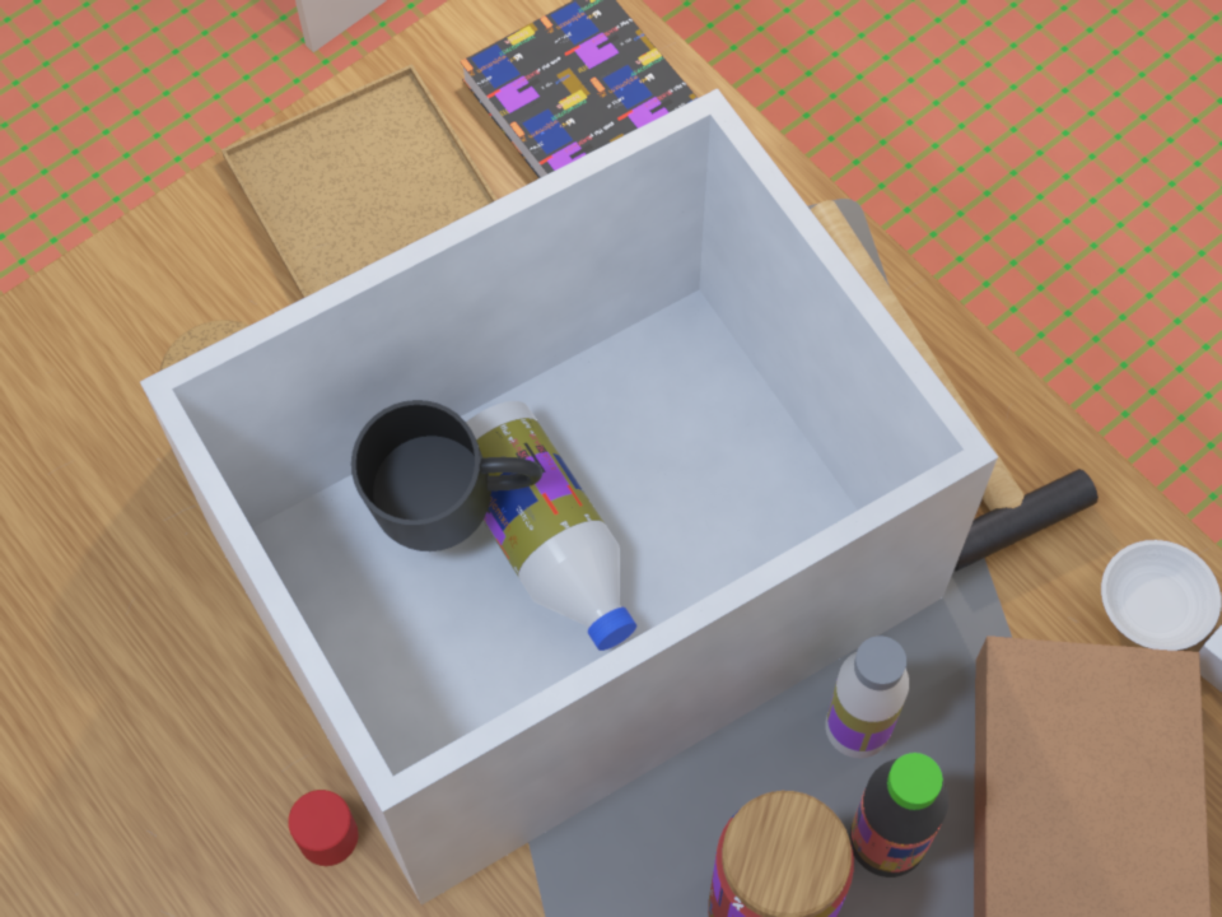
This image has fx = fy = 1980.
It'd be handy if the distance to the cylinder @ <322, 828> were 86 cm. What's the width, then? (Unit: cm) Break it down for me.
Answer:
Distance ≈ 122.6 cm
Edges: (296, 841), (350, 814)
Size in the image = √((350 − 296)² + (841 − 814)²) = 60 px
Real size = distance × size in the image ÷ focal length = 122.6 × 60 ÷ 1980 = 3.7 cm
